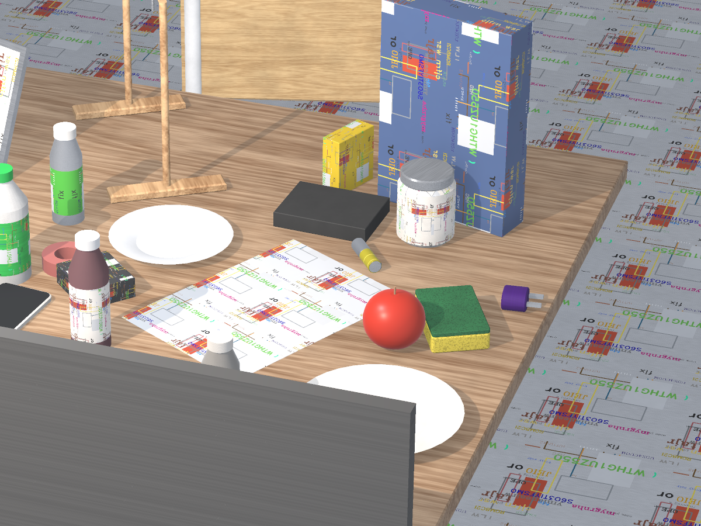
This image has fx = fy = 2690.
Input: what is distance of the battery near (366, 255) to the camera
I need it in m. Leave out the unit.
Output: 3.48
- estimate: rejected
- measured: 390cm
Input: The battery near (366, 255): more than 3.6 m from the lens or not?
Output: yes
